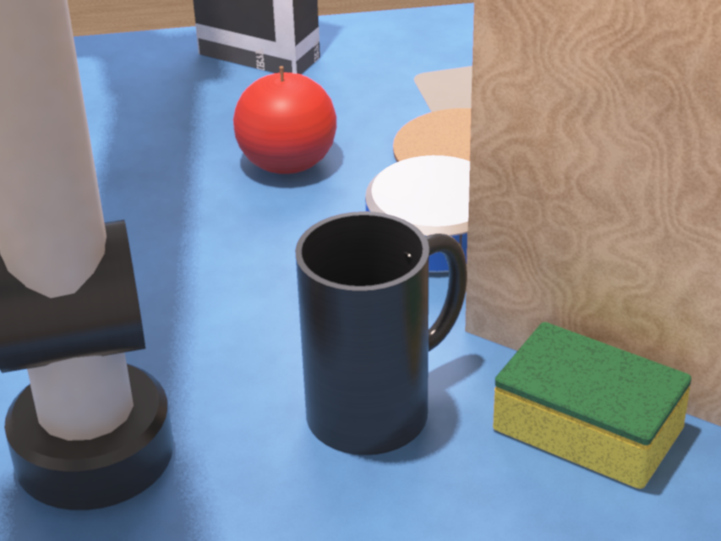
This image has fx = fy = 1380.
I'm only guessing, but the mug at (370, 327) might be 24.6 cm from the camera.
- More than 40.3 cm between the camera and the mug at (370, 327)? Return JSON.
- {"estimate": true}
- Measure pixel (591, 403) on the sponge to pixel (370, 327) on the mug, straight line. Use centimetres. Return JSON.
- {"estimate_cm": 11.8}
